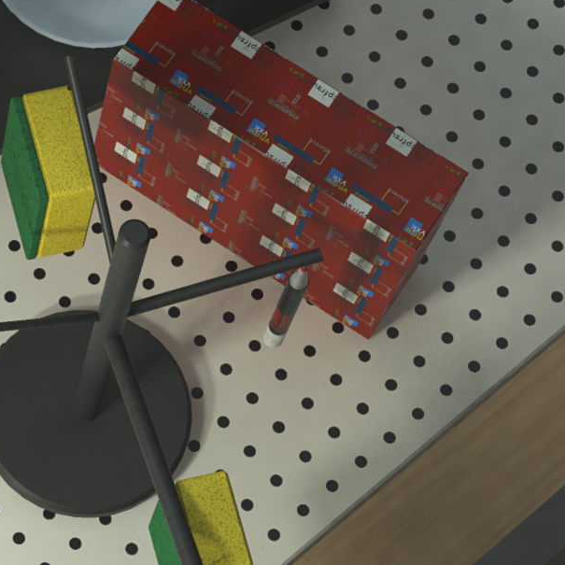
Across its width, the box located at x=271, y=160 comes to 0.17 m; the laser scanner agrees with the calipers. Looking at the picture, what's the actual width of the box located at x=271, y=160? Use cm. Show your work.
Physical size: about 17.0 cm (your figure)
There's nothing to calculate: the width is 17.0 cm.
